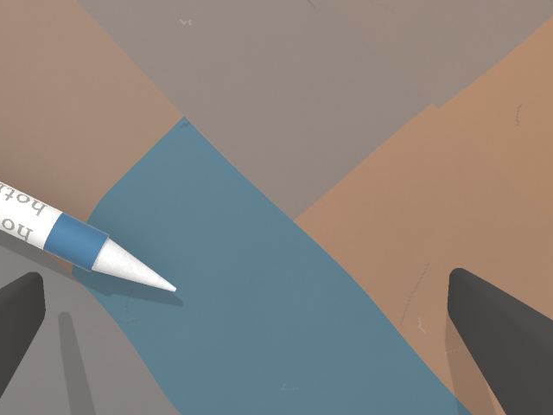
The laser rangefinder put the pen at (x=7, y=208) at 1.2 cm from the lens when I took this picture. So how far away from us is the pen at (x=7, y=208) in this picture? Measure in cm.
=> It looks closer to 16.2 cm, so I'd double-check that 1.2 cm.
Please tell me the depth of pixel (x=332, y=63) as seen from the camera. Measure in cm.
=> approx. 16.7 cm
